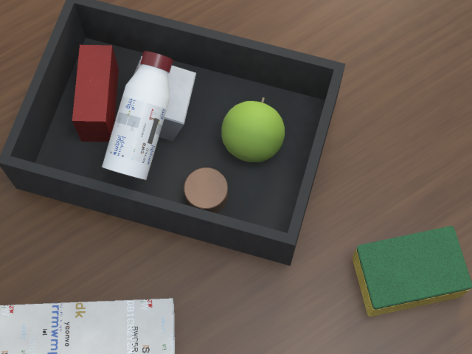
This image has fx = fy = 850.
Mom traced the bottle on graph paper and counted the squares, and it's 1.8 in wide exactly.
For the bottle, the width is 1.8 in.
